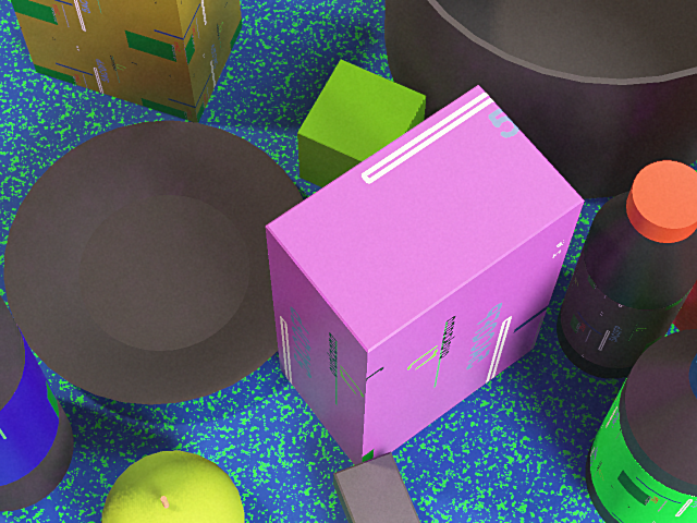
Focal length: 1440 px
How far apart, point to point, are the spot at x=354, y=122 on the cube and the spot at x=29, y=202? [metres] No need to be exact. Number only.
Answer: 0.16
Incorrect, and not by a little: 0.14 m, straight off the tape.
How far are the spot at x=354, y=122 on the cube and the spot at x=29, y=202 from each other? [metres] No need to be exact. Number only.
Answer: 0.14
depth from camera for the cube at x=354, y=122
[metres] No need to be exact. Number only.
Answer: 0.6
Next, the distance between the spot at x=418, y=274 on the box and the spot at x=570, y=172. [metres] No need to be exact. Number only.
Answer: 0.16
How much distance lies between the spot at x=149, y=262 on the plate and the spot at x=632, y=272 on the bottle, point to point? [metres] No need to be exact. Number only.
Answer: 0.21
